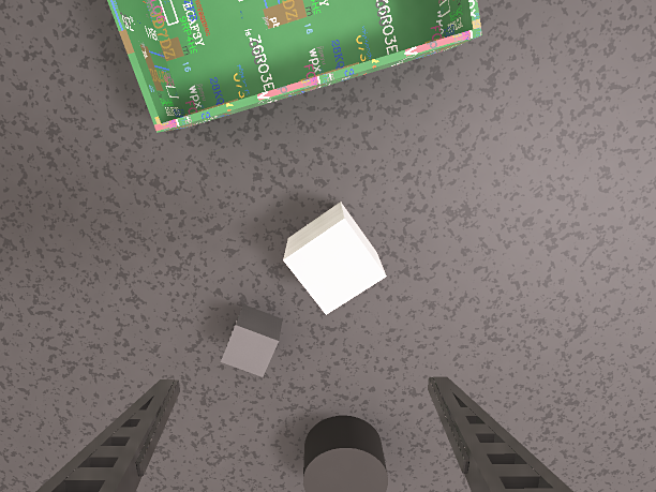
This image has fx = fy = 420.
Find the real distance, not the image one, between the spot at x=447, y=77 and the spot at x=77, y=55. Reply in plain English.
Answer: About 169mm, straight-line.
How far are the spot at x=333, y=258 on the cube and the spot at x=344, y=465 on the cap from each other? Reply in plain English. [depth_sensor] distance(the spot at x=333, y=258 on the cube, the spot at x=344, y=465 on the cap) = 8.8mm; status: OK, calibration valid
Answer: It looks closer to 123mm, so I'd double-check that 8.8mm.
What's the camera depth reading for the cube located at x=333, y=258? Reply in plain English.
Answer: About 187mm from the camera.
